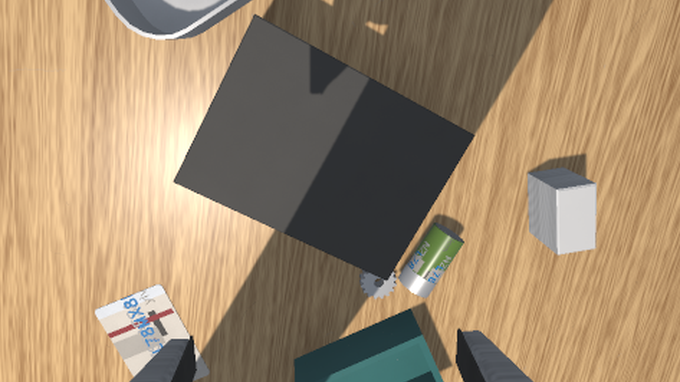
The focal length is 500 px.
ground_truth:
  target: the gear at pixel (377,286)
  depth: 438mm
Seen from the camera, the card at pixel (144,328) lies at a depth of 436mm.
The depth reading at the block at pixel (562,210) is 388mm.
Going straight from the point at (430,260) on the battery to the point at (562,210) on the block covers 109mm.
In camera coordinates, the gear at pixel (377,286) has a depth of 438mm.
